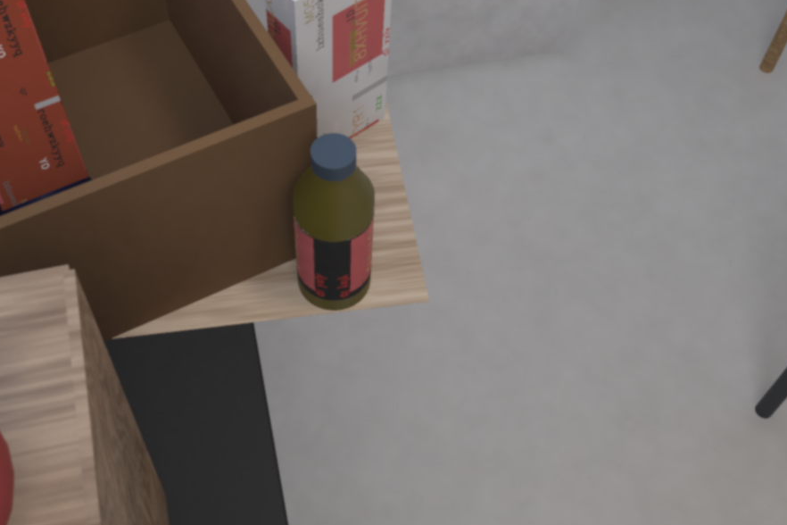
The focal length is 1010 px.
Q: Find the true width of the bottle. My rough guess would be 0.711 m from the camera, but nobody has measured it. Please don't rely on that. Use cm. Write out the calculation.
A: Distance ≈ 69.5 cm
Edge pixels: (294, 221), (373, 221)
Span in the image = 373 − 294 = 79 px
Actual span = distance × span in the image / focal length = 69.5 × 79 / 1010 = 5.4 cm
